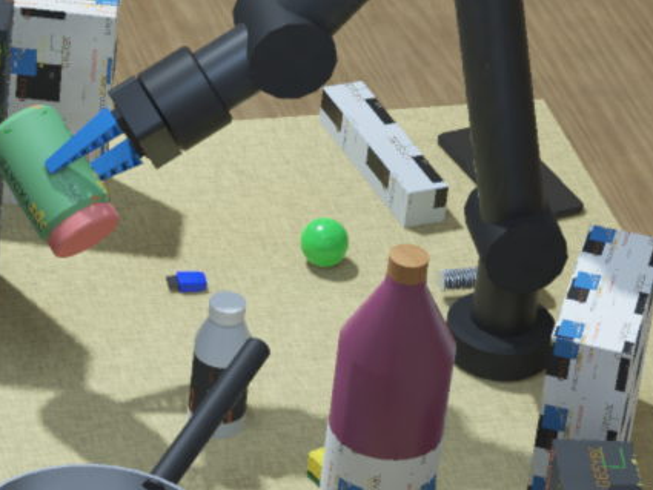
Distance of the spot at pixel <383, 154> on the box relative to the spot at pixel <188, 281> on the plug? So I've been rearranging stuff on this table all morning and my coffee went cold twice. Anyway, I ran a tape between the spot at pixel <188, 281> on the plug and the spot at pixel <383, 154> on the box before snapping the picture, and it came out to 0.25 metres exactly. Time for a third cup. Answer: 0.25 metres
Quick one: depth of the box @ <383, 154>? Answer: ~3.35 metres
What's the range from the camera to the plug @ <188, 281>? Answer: ~3.21 metres
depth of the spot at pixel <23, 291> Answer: ~3.19 metres
